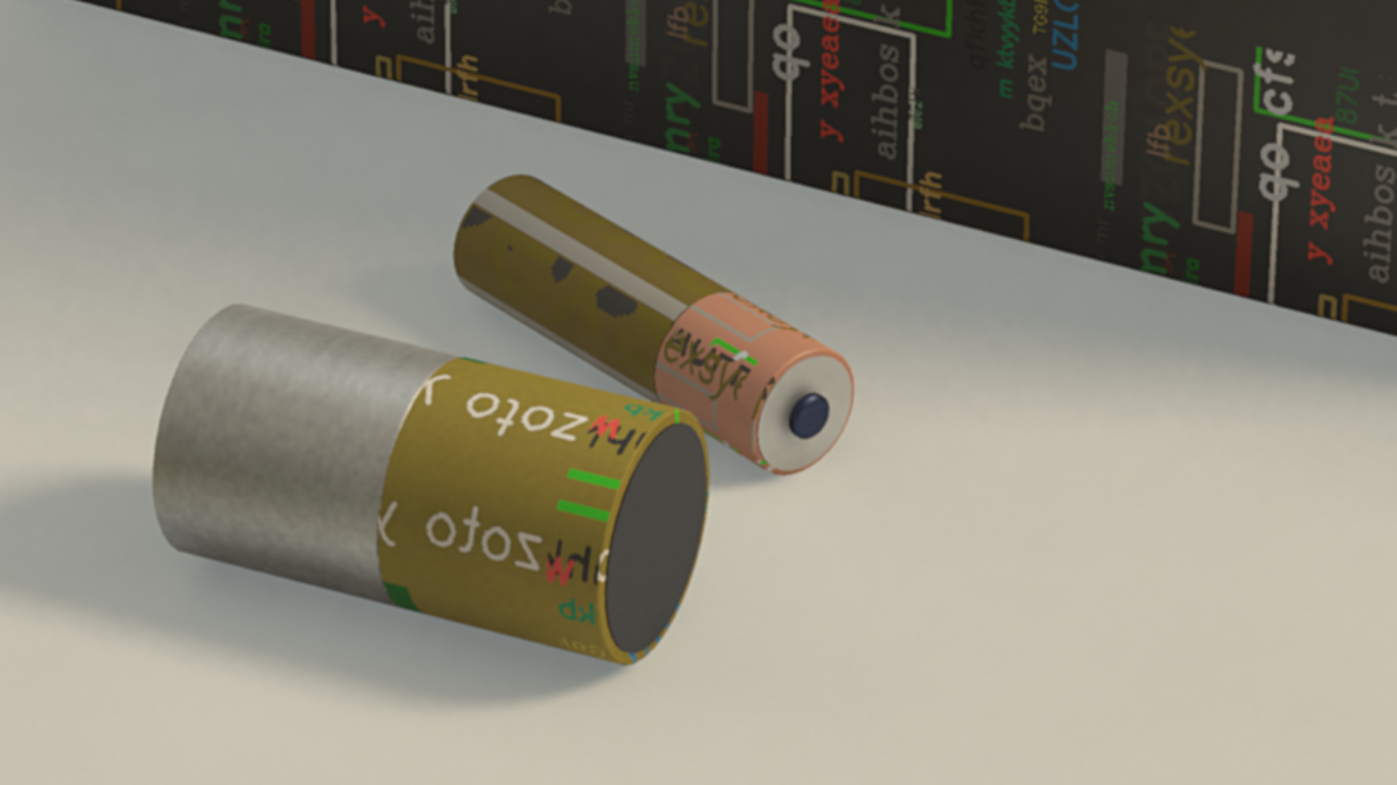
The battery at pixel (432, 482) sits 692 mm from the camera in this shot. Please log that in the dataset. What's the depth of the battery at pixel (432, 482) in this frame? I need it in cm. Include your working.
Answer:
Depth ≈ 69.2 cm (your figure)
No estimate is needed, so the answer is 69.2 cm.
